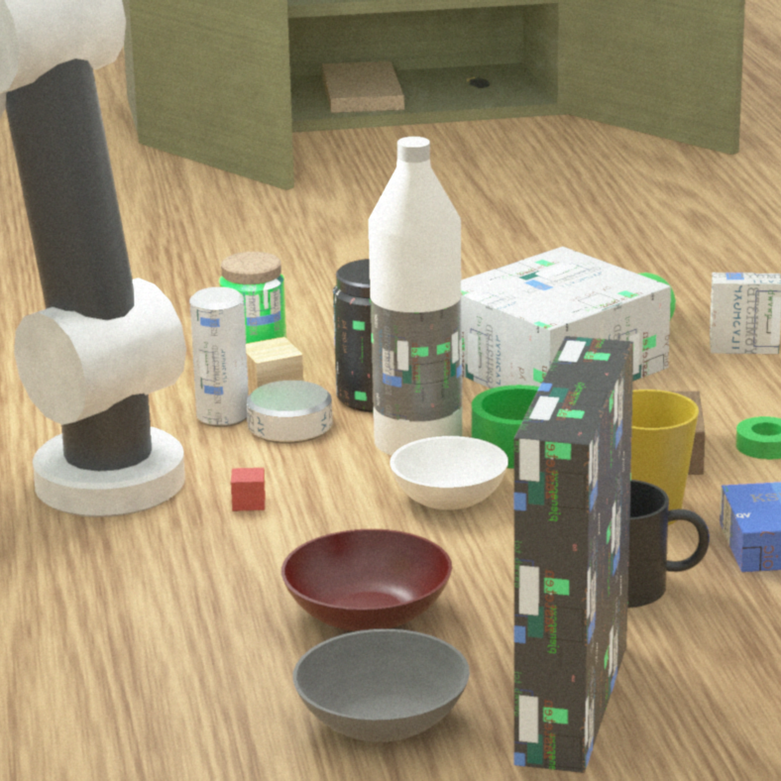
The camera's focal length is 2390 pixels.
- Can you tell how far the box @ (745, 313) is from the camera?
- The box @ (745, 313) is at a depth of 2.57m.
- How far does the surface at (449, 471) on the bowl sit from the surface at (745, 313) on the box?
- The direct distance between the surface at (745, 313) on the box and the surface at (449, 471) on the bowl works out to 0.44m.
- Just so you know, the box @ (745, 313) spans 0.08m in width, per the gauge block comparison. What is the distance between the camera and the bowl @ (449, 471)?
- The distance from the camera to the bowl @ (449, 471) is 2.46m.
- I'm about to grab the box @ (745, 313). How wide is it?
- Width-wise, the box @ (745, 313) comes in at 0.08m.
